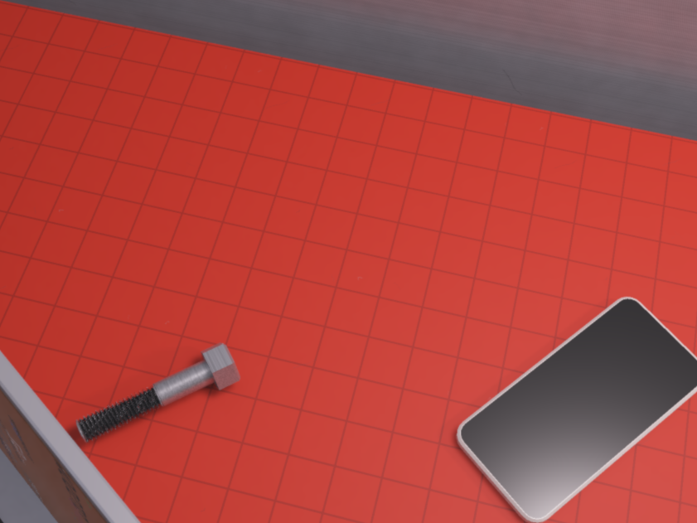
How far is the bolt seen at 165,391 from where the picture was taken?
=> about 58.5 cm
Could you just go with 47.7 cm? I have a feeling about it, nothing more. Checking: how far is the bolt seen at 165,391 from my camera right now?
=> about 58.5 cm
